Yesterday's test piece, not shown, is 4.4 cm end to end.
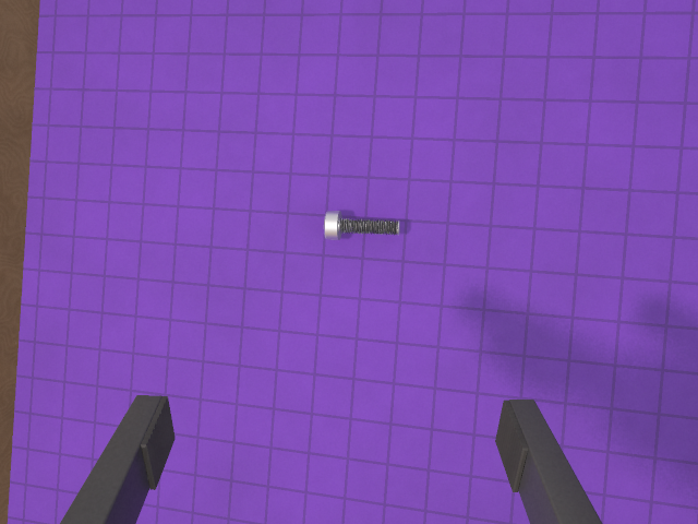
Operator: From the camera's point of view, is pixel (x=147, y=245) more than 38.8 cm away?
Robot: No
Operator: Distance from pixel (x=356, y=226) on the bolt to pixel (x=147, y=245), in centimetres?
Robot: 12.3
